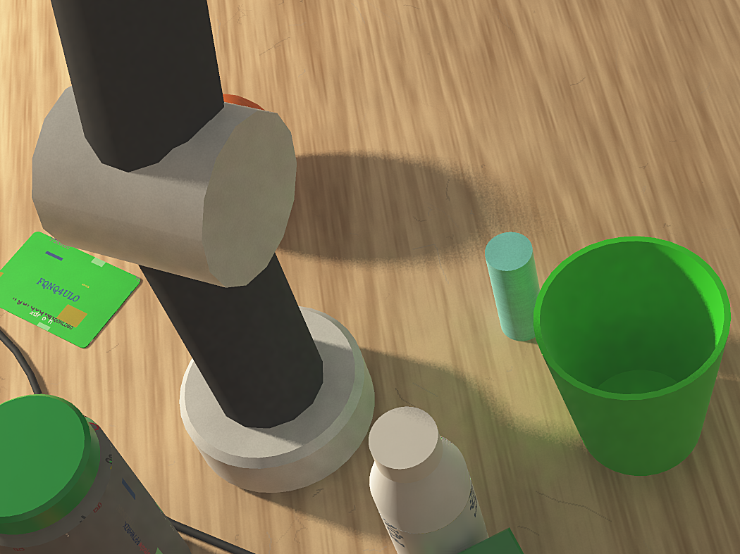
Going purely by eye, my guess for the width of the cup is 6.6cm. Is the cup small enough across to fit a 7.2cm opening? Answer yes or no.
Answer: No.
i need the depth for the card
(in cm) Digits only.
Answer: 80.9
